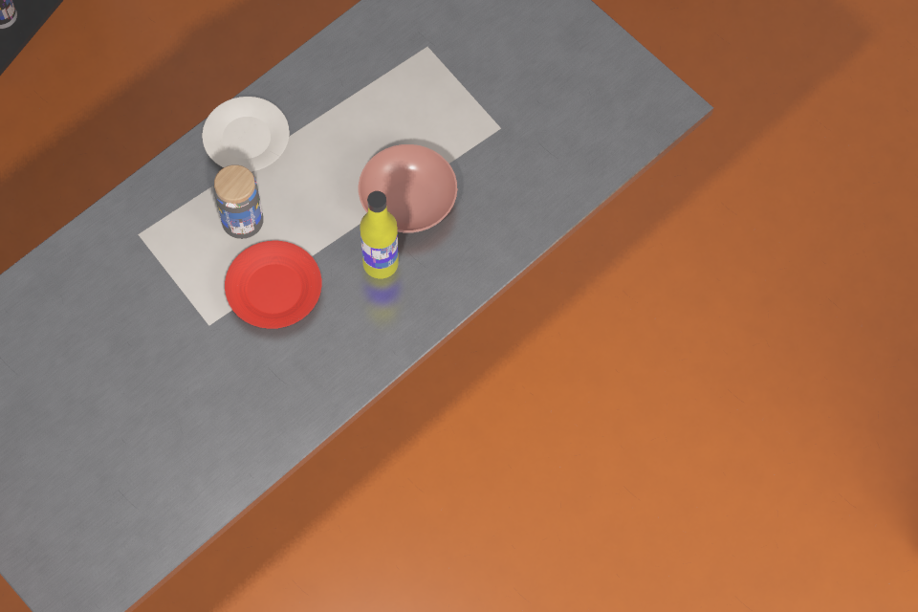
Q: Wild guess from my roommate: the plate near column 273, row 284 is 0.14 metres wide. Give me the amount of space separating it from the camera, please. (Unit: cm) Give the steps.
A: Real size ≈ 15.9 cm
Edges: (225, 284), (320, 284)
Size in the image = 320 − 225 = 95 px
Focal length ≈ 1690 px
Depth = focal length × real size / size in the image = 1690 × 15.9 / 95 = 282.9 cm
